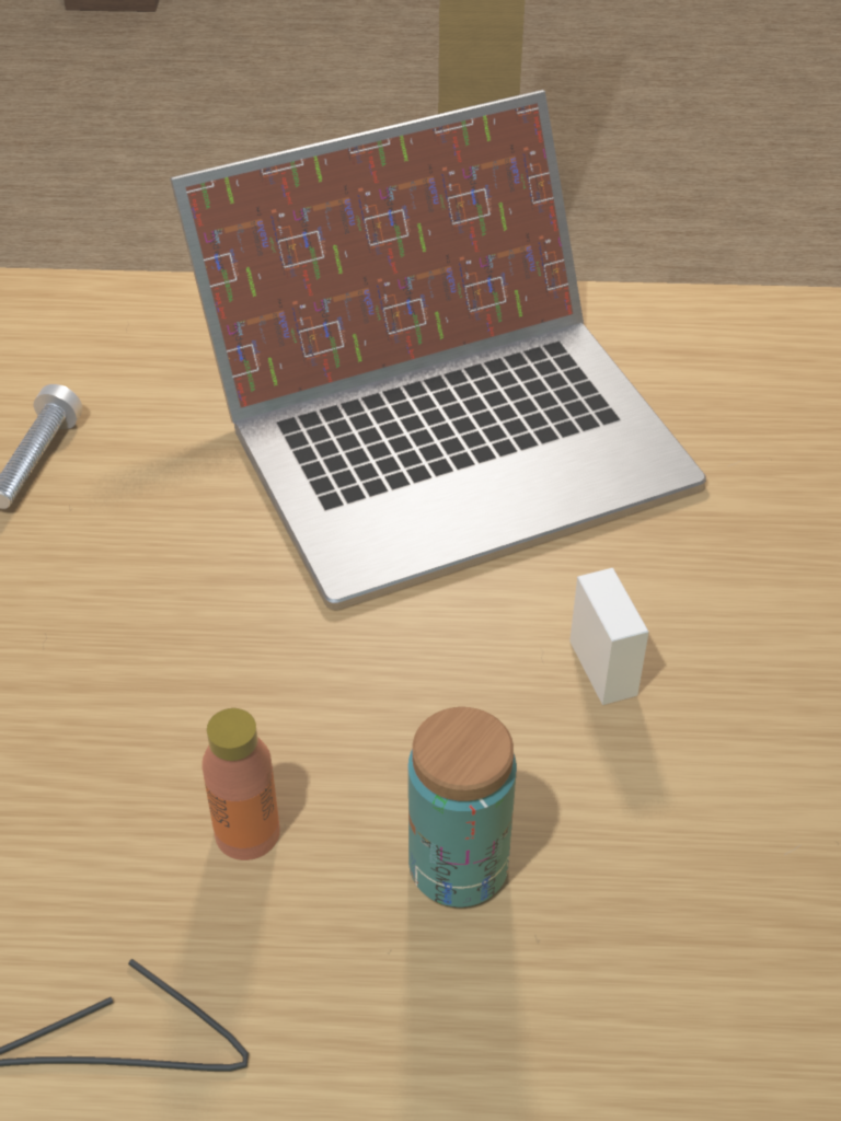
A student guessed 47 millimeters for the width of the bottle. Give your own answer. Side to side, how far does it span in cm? 4.1
